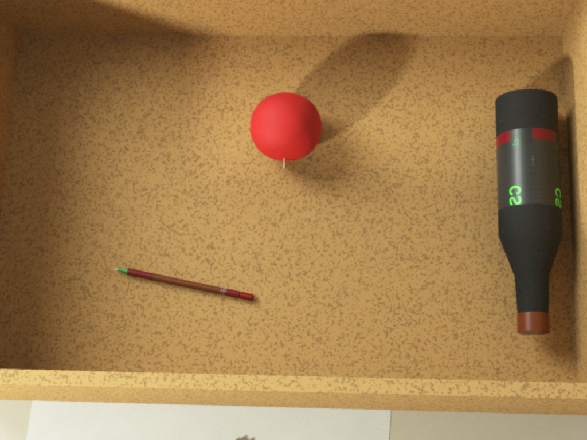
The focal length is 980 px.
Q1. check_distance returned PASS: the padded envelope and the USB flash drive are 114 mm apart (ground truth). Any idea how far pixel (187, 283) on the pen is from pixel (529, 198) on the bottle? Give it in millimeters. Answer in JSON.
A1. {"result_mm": 339}

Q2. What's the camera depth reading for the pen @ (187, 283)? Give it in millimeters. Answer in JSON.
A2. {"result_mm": 971}

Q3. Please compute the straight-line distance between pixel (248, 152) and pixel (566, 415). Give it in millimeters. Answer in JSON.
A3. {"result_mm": 404}

